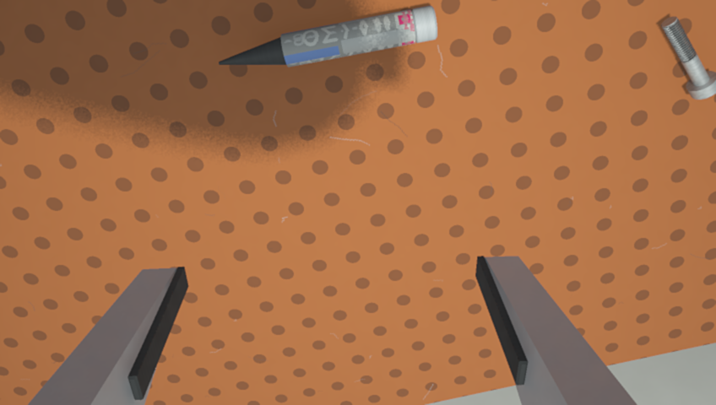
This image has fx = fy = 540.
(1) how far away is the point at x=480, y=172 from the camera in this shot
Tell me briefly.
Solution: Roughly 0.324 m.
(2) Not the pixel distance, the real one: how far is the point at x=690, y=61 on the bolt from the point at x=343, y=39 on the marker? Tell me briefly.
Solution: Looks like 0.18 m.
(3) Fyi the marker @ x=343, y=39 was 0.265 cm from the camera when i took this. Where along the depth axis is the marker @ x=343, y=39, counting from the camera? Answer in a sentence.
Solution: It looks closer to 0.265 m, so I'd double-check that 0.265 cm.
